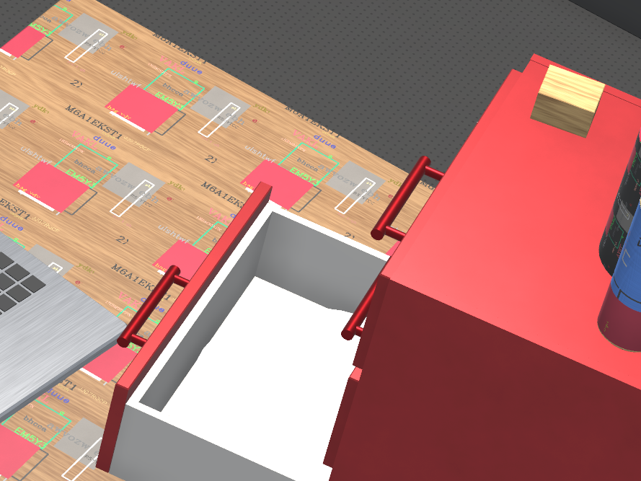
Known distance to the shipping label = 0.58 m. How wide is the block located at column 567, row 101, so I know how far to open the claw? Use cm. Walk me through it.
Depth: about 288.6 cm
Opposite edges: (538, 91), (595, 111)
Size in pixels = sqrt((595 - 538)^2 + (111 - 91)^2) = 60 px
Focal length: about 3540 px
True size = depth * size in pixels / focal length = 288.6 * 60 / 3540 = 4.9 cm
